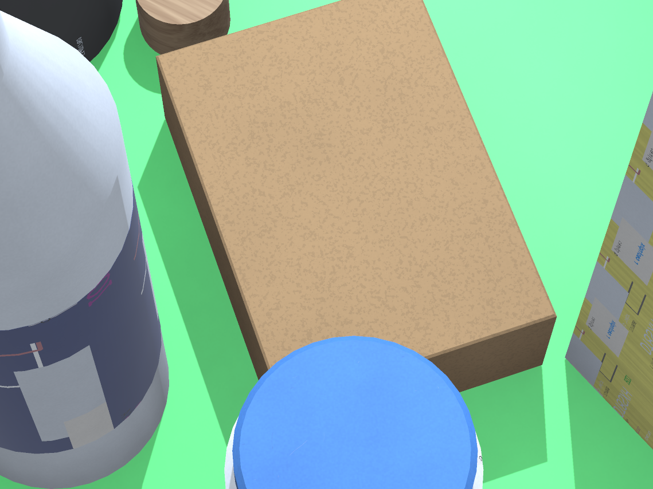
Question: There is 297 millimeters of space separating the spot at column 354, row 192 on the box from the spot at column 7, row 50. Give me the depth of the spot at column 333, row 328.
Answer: 896 millimeters

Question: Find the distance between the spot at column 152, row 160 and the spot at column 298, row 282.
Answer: 135 millimeters

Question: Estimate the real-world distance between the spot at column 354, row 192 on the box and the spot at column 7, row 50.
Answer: 297 millimeters

